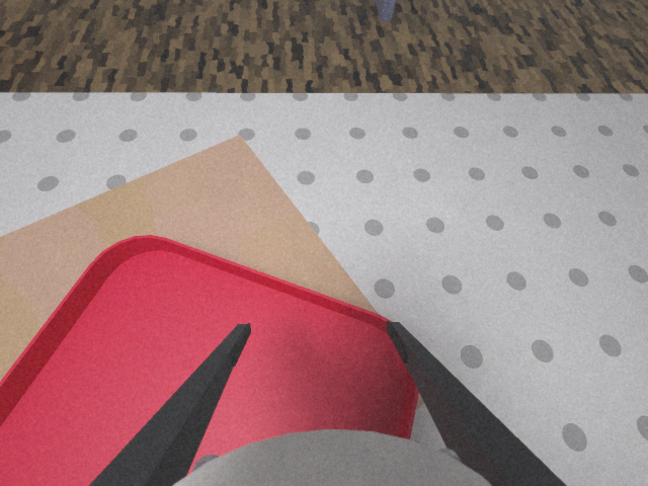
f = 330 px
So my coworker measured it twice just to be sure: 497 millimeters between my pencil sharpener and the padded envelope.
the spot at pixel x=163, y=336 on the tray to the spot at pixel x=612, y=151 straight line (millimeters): 453
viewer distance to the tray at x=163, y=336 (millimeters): 222
